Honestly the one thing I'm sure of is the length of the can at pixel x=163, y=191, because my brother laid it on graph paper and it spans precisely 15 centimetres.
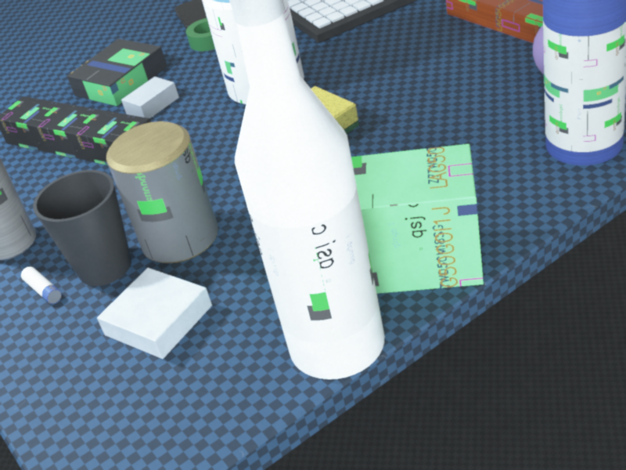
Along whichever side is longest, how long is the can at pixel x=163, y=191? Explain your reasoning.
Physical size = 15.0 cm (as stated)
Answer: 15.0 cm
